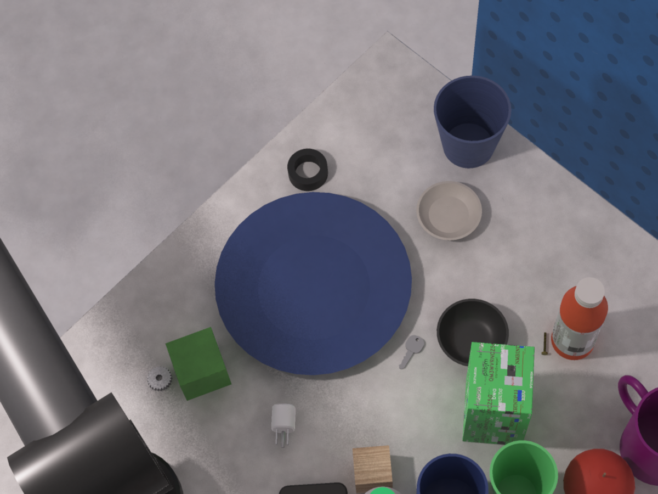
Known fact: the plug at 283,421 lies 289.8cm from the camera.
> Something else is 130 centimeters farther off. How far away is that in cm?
419.8
